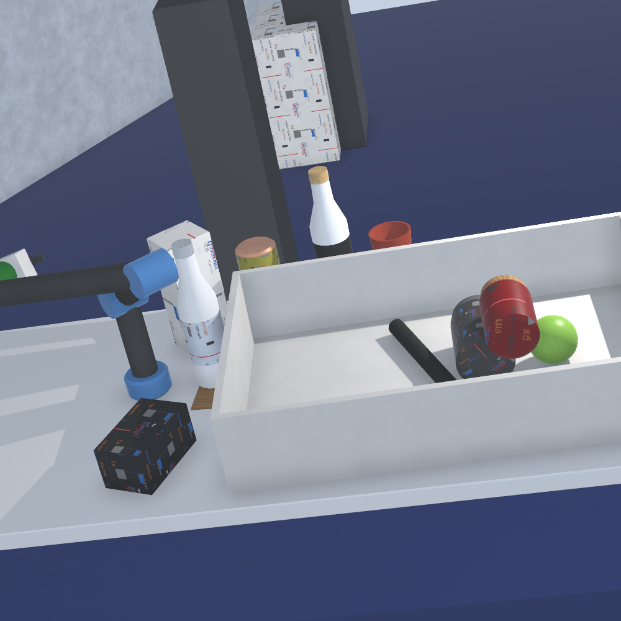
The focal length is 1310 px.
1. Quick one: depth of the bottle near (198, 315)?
1.9 metres
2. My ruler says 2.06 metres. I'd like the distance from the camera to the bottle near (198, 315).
2.06 metres
